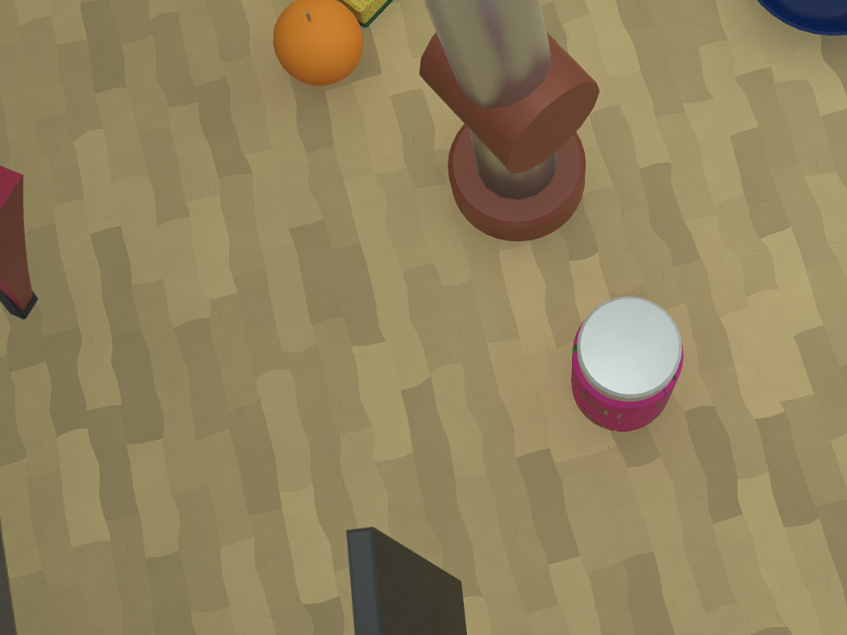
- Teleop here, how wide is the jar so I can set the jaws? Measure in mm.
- 68mm.
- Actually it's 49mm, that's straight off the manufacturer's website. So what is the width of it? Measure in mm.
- 49mm.
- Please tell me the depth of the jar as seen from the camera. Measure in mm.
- 519mm.
